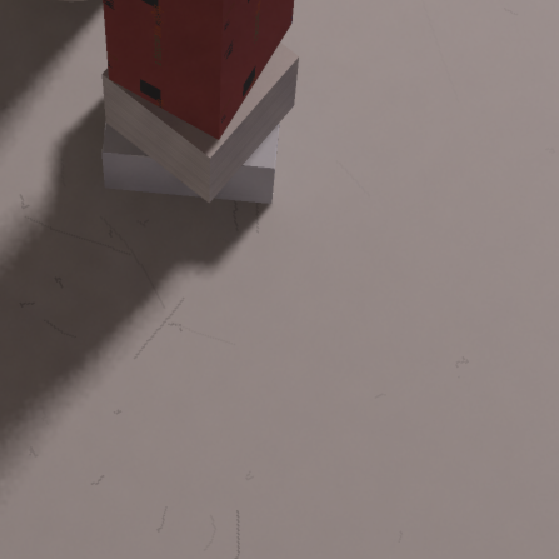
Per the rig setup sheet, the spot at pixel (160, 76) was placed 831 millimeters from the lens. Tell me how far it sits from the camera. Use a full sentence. The camera is separated from the spot at pixel (160, 76) by 831 millimeters.
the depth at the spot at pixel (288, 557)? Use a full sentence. In camera coordinates, the spot at pixel (288, 557) has a depth of 898 millimeters.
